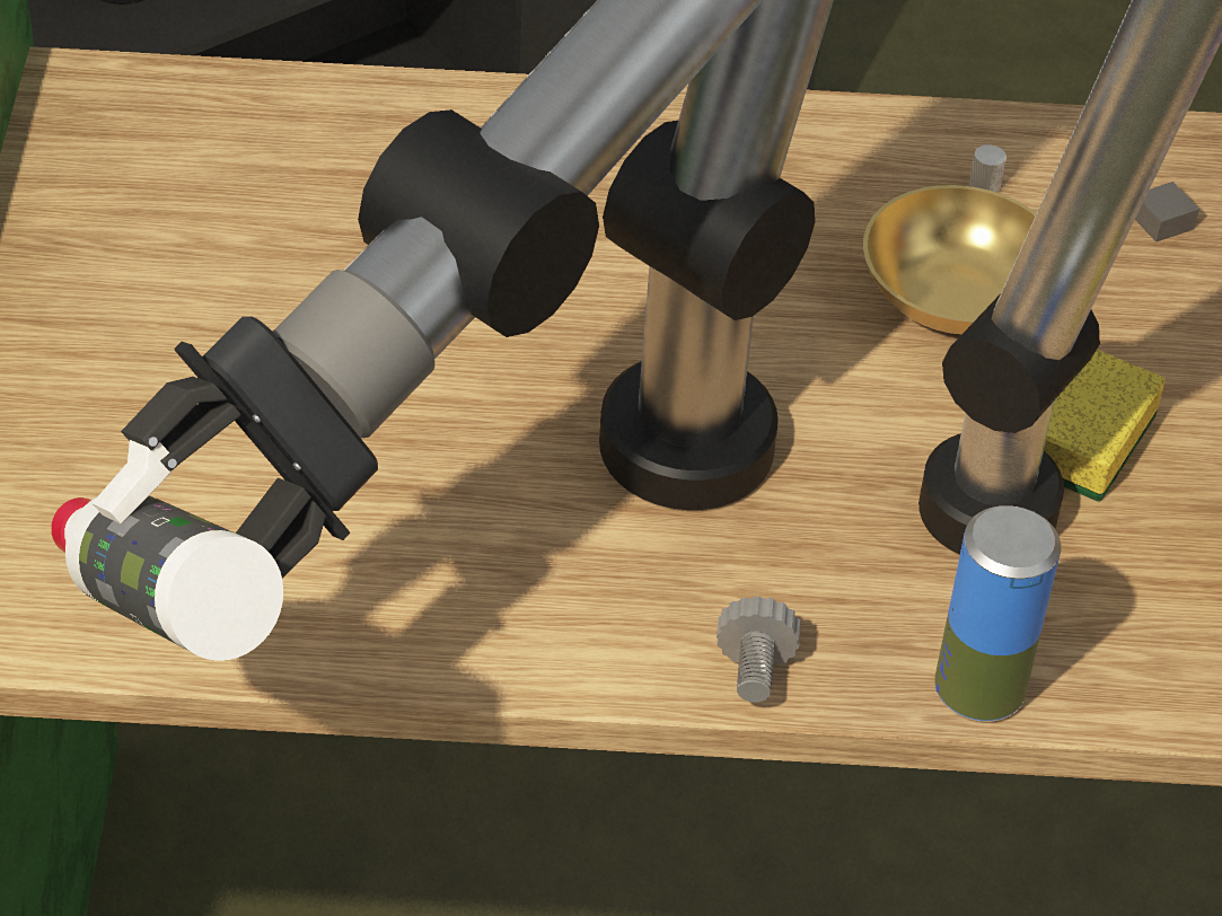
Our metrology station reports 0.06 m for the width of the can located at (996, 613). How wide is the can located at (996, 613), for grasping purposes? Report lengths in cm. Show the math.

Physical span ≈ 6.0 cm (as stated)
So the width is 6.0 cm.
